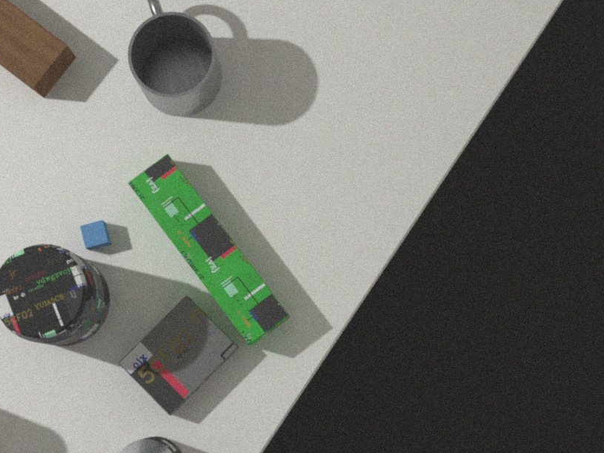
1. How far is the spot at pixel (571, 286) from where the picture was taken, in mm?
2161 millimetres
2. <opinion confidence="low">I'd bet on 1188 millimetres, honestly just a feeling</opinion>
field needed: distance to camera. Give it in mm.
2161 millimetres
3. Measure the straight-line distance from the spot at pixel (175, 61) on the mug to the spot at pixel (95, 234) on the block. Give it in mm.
188 millimetres
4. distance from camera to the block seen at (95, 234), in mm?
1291 millimetres
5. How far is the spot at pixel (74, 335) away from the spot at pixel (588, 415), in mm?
1147 millimetres
